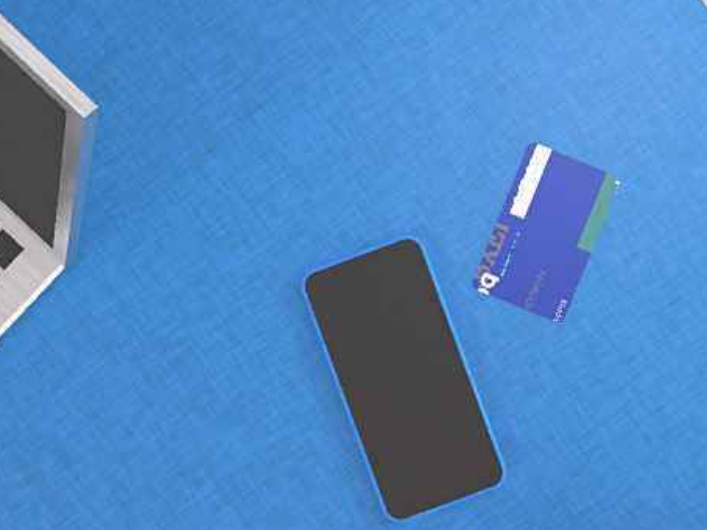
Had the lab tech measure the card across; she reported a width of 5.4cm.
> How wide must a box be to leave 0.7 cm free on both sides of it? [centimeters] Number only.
6.8
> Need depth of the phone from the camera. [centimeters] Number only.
65.6
